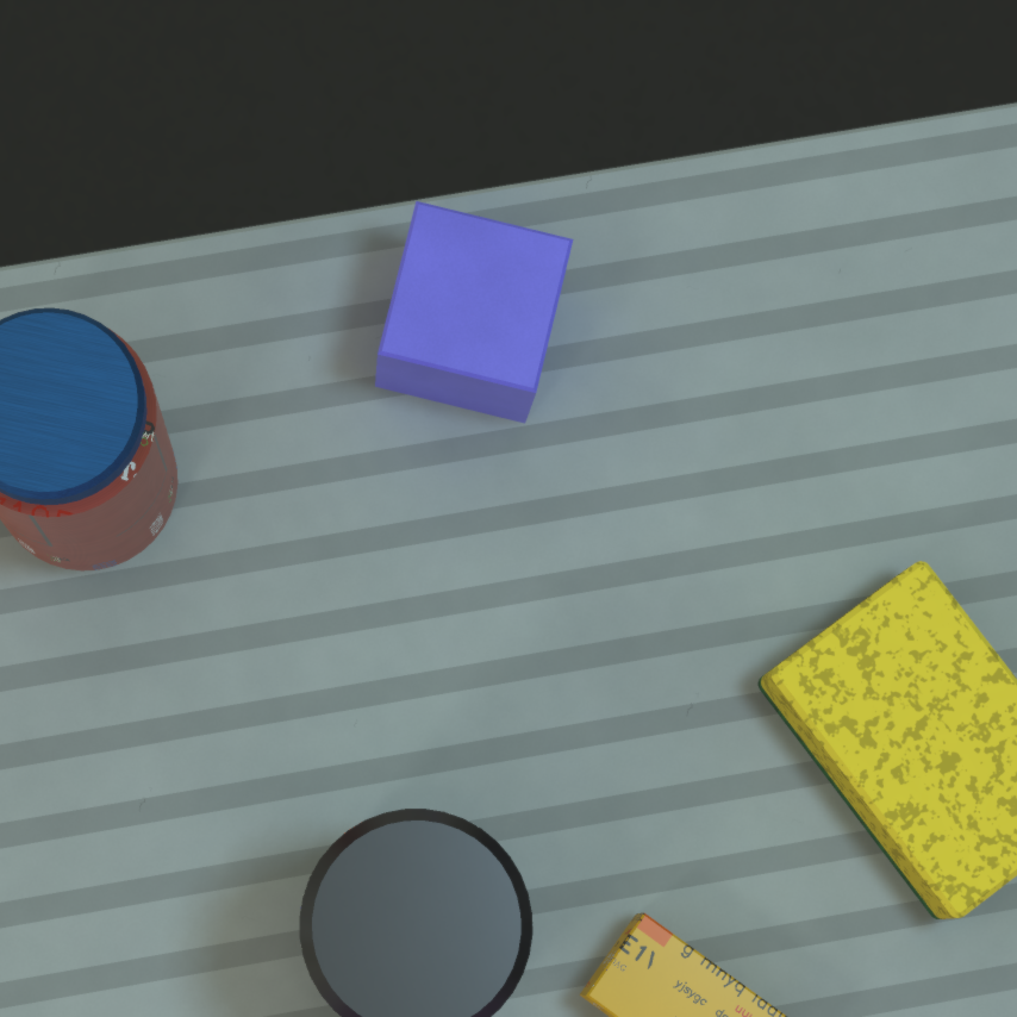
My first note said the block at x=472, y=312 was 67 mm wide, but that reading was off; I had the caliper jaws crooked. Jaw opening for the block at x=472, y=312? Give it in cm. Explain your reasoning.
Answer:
Depth ≈ 94.6 cm
Edge pixels: (393, 293), (551, 331)
Span in pixels = √((551 − 393)² + (331 − 293)²) = 163 px
Focal length ≈ 2730 px
Actual span = depth × span in pixels / focal length = 94.6 × 163 / 2730 = 5.6 cm
